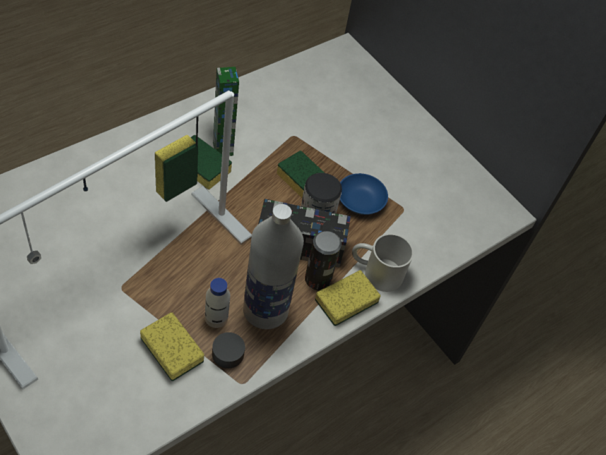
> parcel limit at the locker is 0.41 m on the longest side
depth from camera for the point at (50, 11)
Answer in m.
2.97
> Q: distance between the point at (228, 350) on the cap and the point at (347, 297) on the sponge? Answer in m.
0.25
